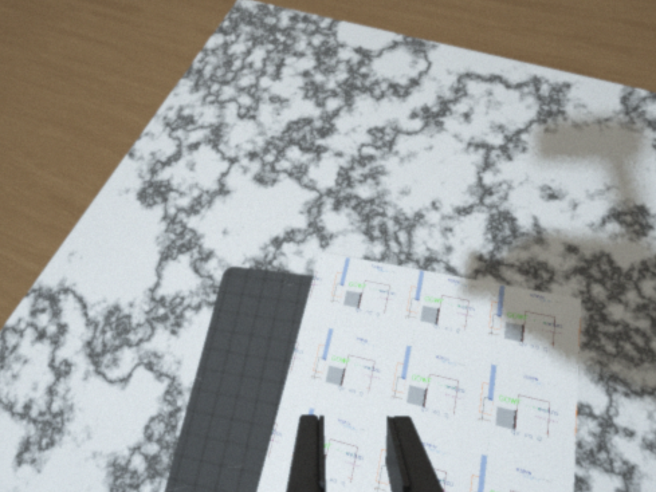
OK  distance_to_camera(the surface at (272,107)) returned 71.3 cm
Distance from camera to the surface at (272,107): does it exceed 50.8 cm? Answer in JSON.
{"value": true}
